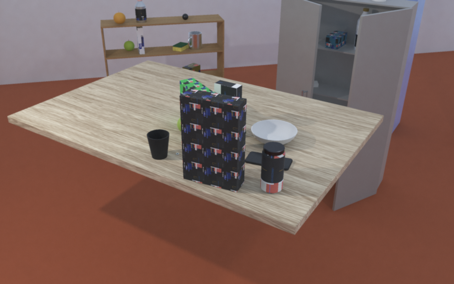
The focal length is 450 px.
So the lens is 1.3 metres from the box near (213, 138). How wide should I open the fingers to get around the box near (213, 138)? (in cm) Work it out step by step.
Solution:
Distance from the camera ≈ 130.0 cm (as stated)
Edges: (181, 139), (245, 141)
Apparent span = √((245 − 181)² + (141 − 139)²) = 64 px
Physical span = distance from the camera × apparent span / focal length = 130.0 × 64 / 450 = 18.5 cm
